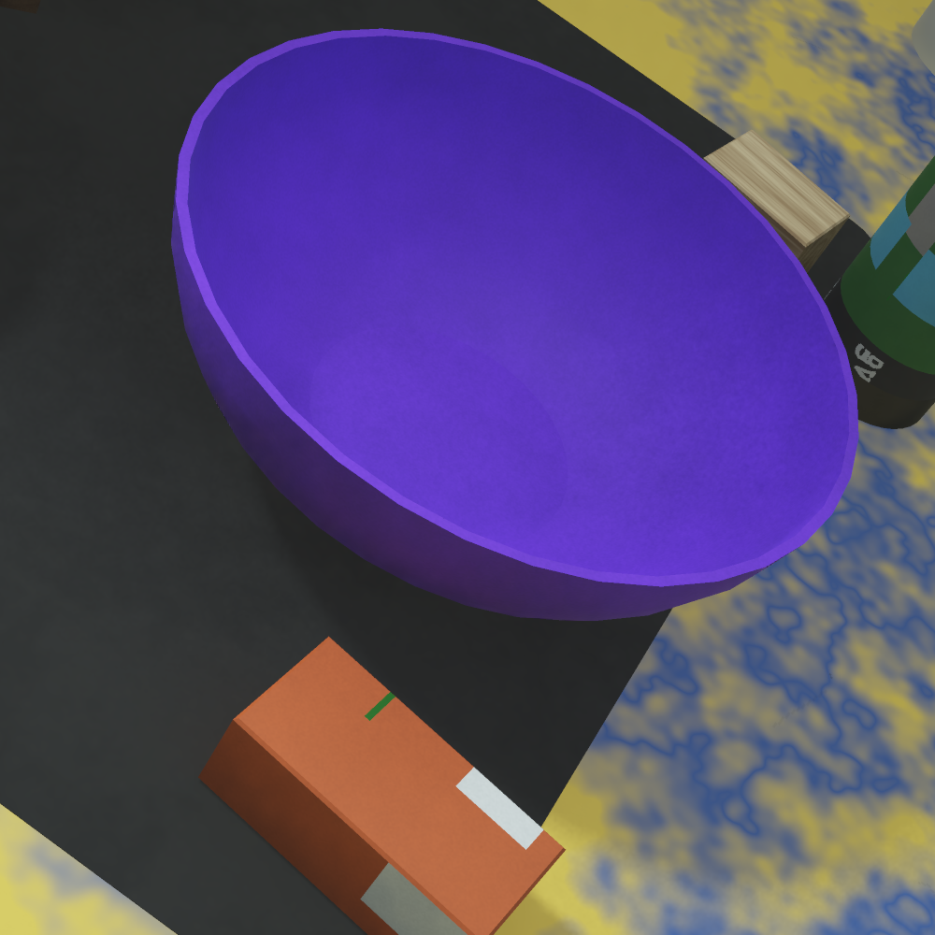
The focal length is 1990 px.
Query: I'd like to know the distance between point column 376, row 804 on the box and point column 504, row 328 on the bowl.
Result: about 7.9 inches
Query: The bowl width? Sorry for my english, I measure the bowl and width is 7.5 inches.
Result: 7.5 inches
